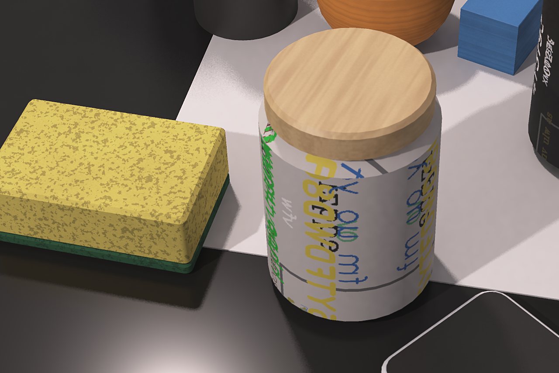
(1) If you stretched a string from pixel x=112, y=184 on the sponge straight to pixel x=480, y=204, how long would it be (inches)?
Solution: 7
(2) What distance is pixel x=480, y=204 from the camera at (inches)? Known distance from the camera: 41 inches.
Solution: 41
